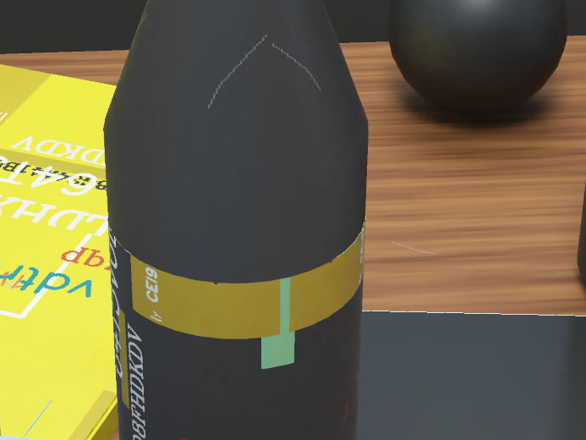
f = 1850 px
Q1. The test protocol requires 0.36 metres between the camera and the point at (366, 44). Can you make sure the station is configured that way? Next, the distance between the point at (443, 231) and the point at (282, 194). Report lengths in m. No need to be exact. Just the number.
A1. 0.25

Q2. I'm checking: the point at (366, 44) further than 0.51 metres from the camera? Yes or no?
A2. yes

